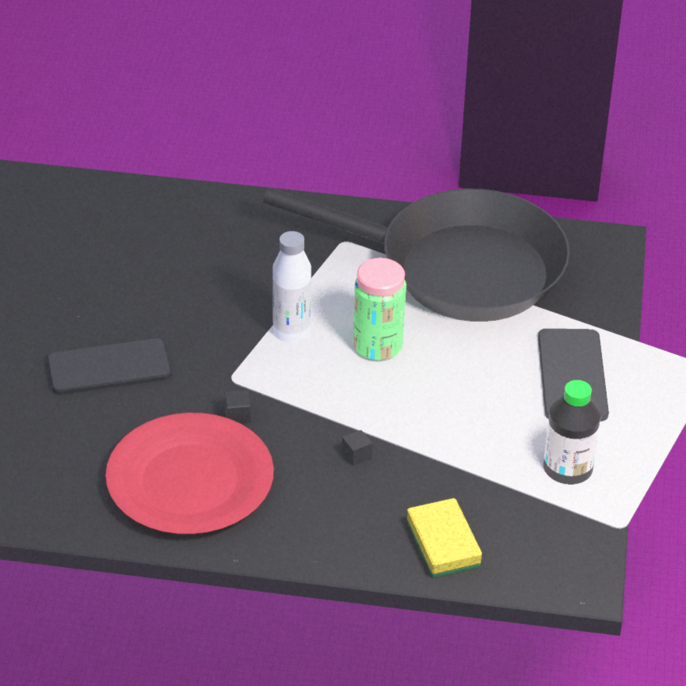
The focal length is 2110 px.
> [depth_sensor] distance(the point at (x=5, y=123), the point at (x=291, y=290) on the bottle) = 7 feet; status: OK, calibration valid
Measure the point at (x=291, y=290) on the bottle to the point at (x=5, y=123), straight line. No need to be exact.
I get 7 feet.
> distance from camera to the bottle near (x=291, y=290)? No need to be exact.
It's 10 feet away.
